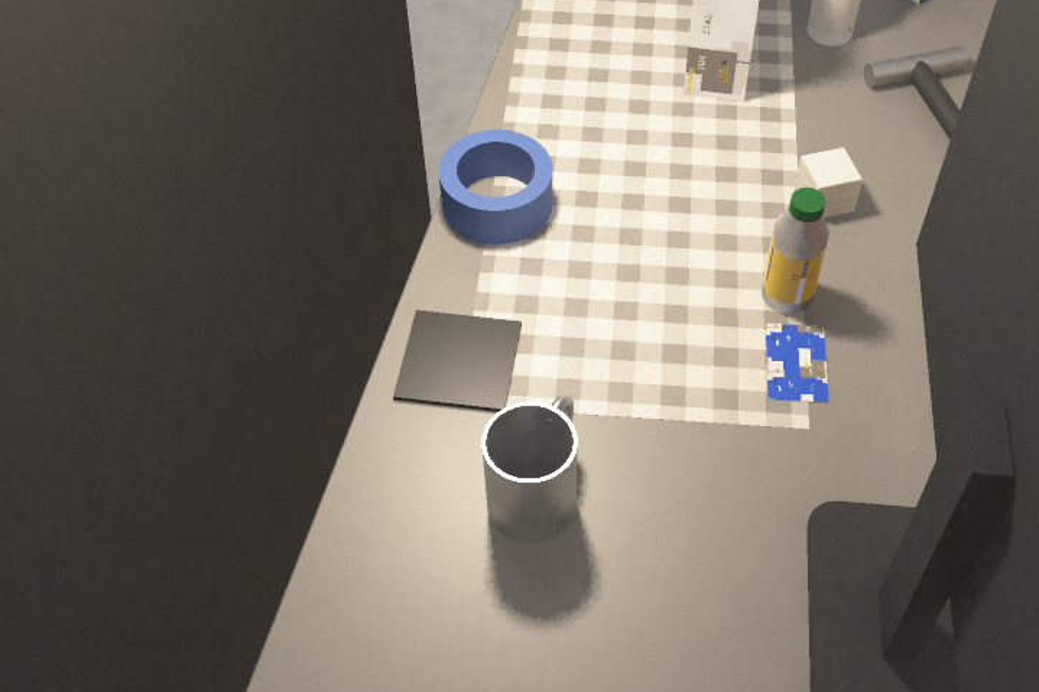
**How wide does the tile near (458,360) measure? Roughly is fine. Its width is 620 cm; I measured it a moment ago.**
I think there's been a mix-up: it looks like 10 cm, not 620 cm.

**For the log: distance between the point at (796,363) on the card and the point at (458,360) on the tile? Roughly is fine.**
31 cm.

